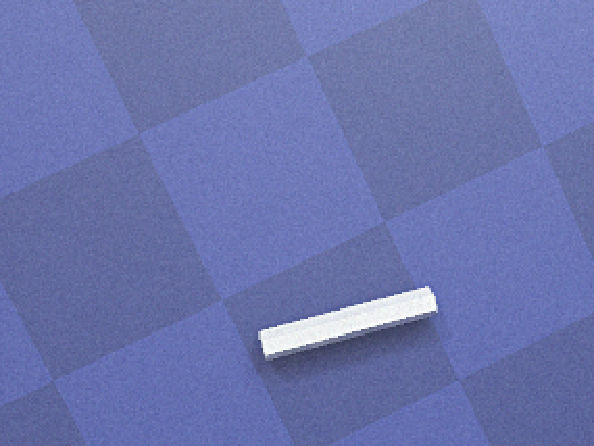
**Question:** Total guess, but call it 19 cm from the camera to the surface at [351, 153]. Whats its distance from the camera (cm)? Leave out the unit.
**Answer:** 25.8

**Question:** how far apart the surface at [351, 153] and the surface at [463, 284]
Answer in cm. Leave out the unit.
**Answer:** 5.3

